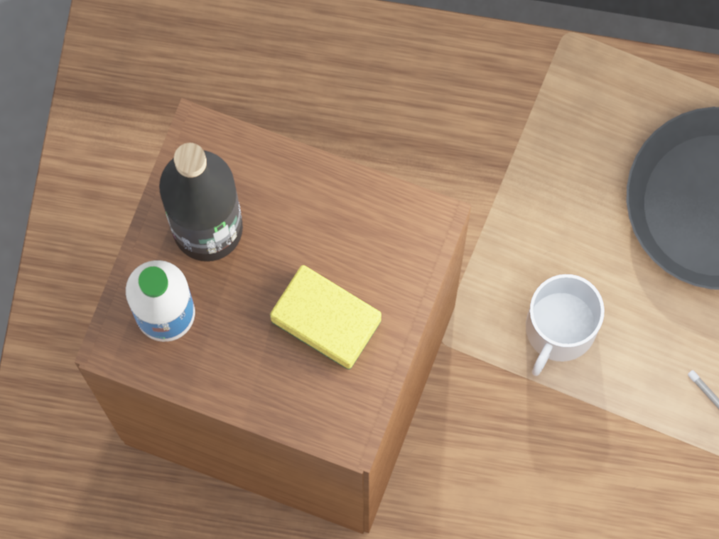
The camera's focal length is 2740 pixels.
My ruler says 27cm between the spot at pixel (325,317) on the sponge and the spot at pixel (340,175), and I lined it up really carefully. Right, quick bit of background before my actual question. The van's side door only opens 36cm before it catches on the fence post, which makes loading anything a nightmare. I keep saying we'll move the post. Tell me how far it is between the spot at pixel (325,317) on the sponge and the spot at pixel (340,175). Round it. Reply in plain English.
27cm
